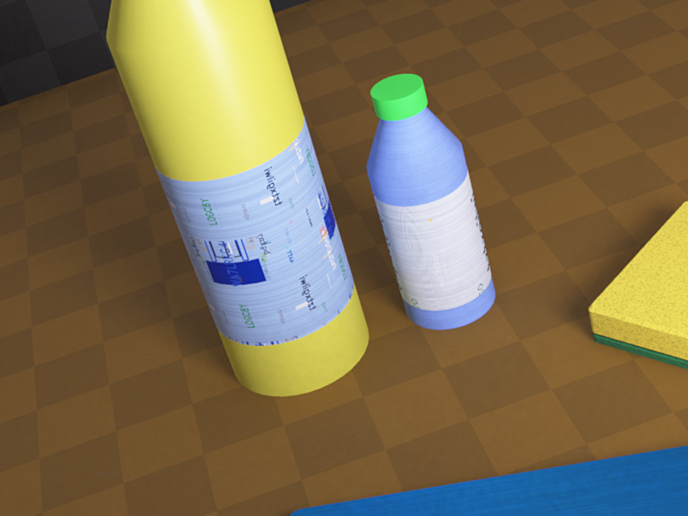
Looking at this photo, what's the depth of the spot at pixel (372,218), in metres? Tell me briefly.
Estimated at 0.899 meters.
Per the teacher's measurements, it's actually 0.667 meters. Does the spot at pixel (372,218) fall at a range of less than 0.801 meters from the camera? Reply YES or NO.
YES.
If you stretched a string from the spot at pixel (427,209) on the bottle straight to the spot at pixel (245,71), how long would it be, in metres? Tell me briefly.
0.105 meters
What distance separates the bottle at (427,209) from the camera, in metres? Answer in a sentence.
The depth is 0.539 meters.
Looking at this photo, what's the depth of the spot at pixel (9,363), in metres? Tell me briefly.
0.64 meters from the camera.
